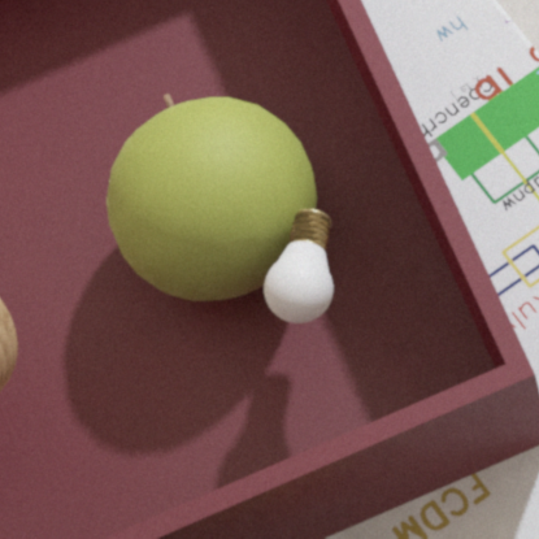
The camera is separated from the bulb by 144 cm.
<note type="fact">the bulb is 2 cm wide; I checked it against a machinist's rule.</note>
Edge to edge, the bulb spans 2 cm.
